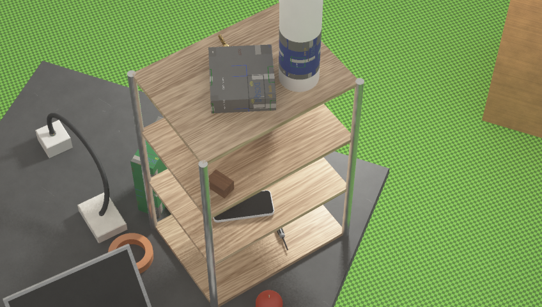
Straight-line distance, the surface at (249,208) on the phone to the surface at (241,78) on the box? 1.4 ft
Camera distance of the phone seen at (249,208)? 8.8 ft
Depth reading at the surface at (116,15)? 15 ft
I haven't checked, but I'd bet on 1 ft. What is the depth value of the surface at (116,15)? 15 ft
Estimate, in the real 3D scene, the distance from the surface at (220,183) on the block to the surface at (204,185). 0.4 ft
